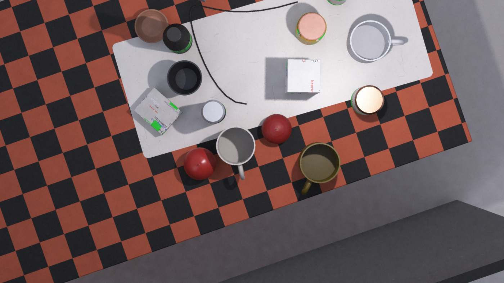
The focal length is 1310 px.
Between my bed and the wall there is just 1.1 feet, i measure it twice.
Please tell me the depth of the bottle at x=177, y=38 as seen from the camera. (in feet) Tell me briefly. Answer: Relative to the camera, the bottle at x=177, y=38 sits at a depth of 9.1 feet.
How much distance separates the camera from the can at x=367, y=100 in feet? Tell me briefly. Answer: The distance between the lens and the can at x=367, y=100 is 9.5 feet.
